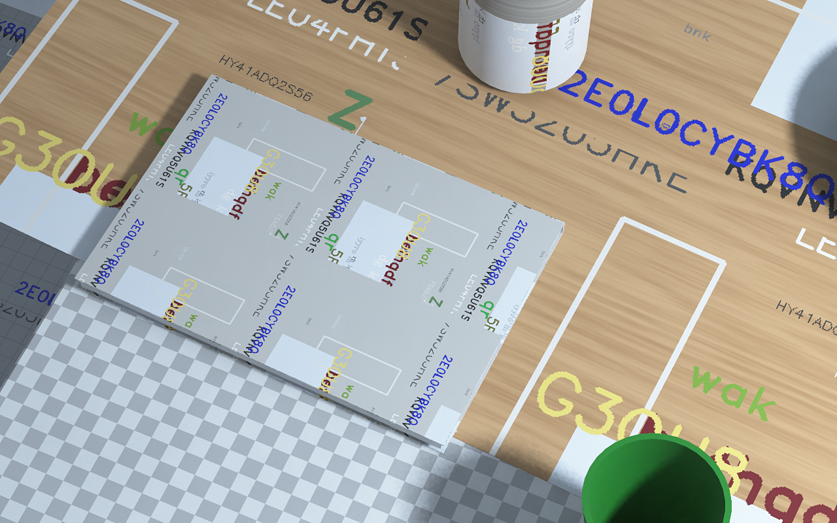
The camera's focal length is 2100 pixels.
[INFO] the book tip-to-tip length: 21.7 centimeters.
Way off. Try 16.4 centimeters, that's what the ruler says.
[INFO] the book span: 16.4 centimeters.
